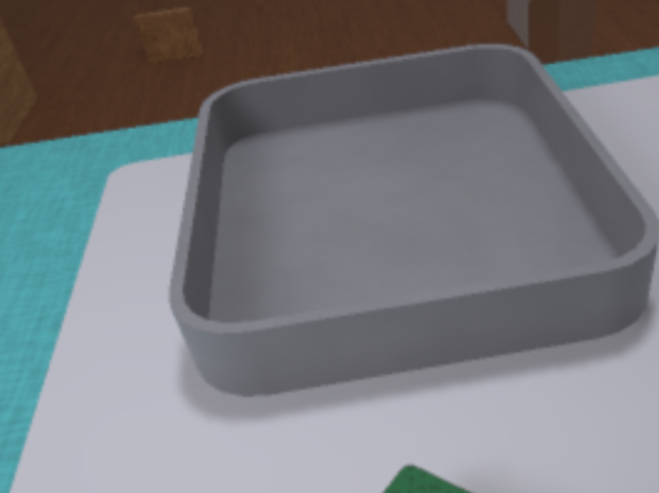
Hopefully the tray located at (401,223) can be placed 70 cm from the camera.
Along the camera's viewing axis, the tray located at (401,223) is 38 cm out.
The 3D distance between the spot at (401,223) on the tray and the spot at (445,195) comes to 4 cm.
